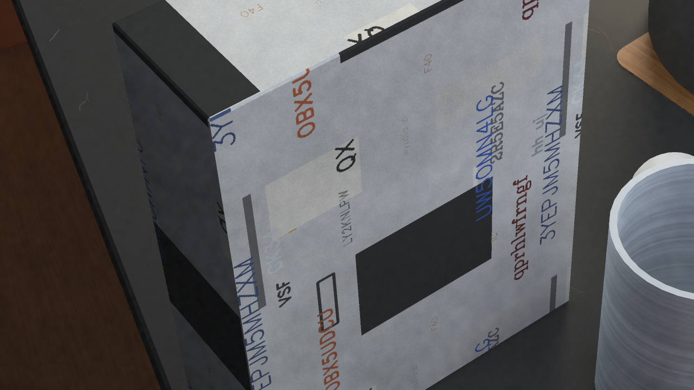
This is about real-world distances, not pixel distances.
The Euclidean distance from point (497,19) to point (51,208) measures 49.6 inches.
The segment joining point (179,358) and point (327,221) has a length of 6.4 inches.
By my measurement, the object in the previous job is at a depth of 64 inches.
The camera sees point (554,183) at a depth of 26.1 inches.
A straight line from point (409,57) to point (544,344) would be 8 inches long.
